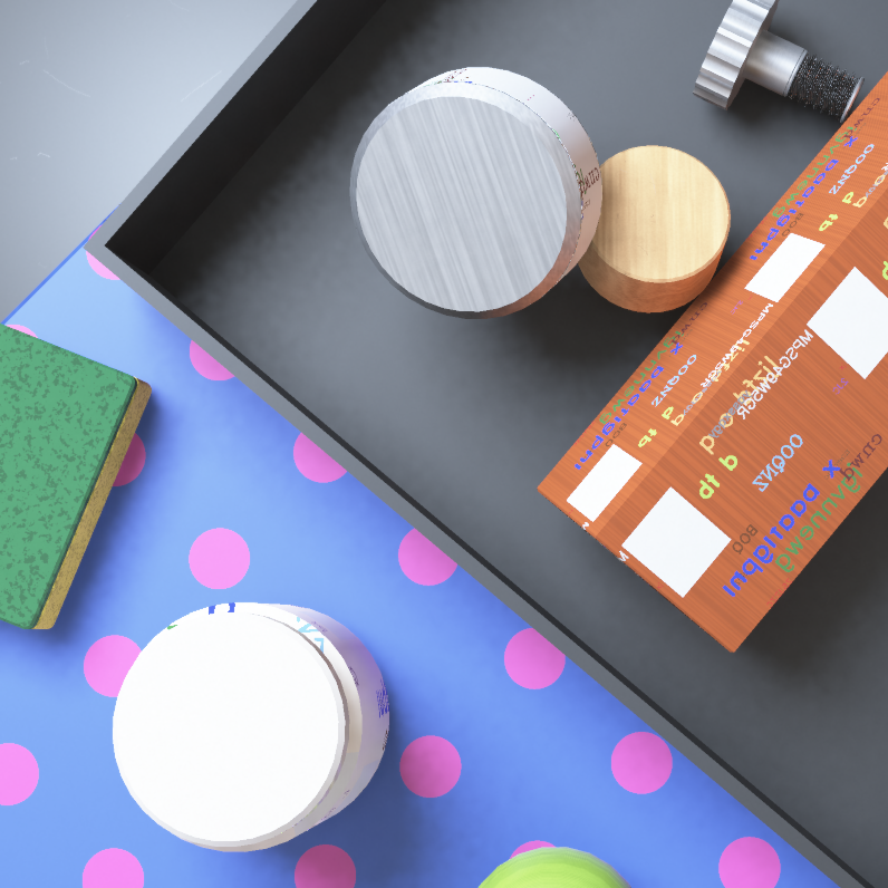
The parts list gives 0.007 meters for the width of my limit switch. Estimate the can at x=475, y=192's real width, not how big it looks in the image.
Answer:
0.088 meters
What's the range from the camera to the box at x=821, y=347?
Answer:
0.827 meters
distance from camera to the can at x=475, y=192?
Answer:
0.821 meters
